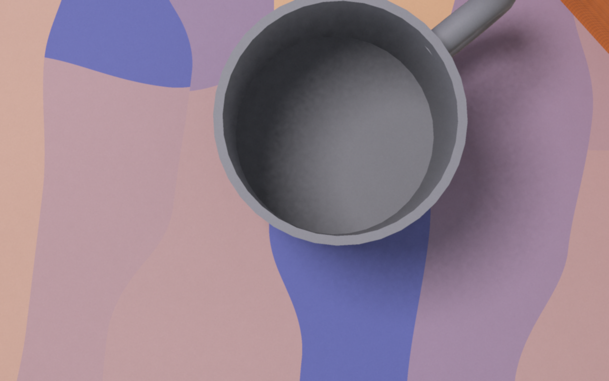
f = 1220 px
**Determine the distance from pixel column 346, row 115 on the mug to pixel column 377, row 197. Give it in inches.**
1.3

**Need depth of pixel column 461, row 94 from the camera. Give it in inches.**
15.2

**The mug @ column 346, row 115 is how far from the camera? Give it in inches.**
18

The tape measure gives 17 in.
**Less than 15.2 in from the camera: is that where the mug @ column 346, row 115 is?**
Nope.

